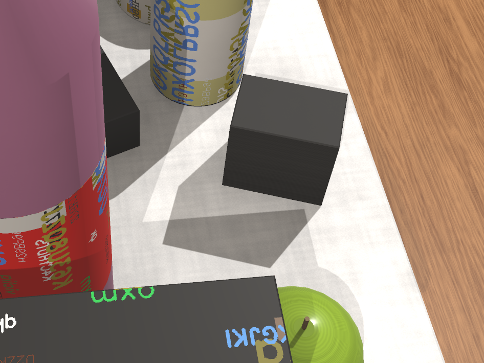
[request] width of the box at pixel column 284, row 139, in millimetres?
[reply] 65 mm
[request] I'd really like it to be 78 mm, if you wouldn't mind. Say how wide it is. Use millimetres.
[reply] 65 mm
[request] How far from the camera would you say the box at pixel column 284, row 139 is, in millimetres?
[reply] 516 mm
